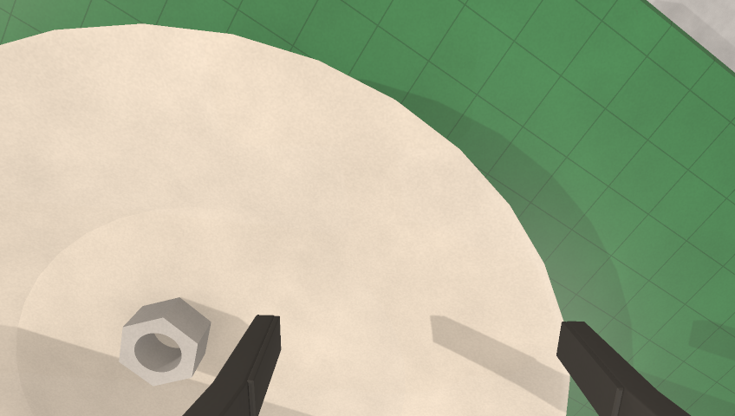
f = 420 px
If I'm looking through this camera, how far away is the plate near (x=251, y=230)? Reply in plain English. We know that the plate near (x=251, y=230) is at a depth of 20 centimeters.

The depth is 20 centimeters.

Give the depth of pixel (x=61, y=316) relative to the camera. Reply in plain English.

The depth is 21 centimeters.

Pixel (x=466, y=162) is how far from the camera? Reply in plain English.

16 centimeters from the camera.

